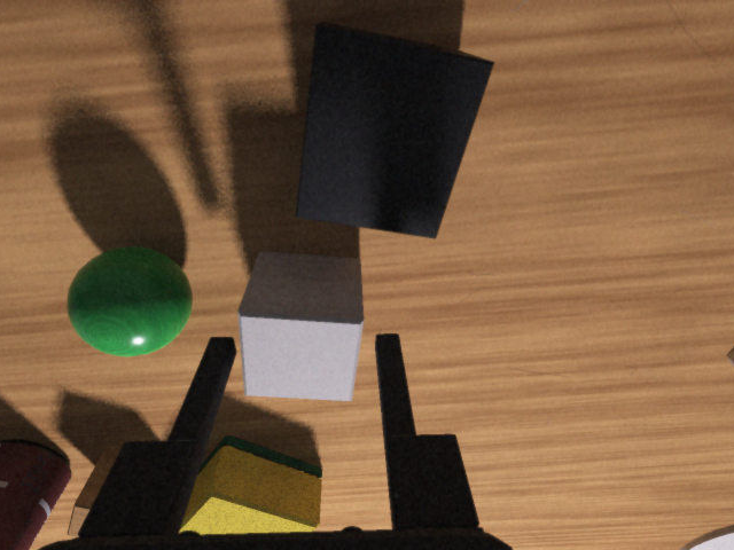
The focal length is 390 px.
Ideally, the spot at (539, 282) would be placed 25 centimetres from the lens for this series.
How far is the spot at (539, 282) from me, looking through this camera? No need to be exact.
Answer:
18 centimetres
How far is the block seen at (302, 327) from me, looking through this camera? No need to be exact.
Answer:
13 centimetres
